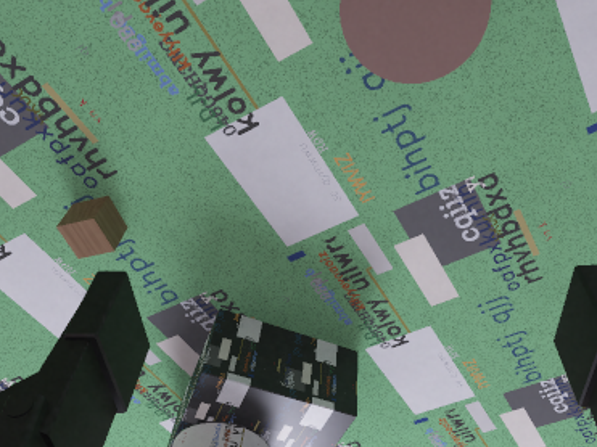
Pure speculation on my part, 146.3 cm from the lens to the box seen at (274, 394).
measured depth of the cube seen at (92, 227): 43.9 cm.
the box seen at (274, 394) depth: 46.8 cm.
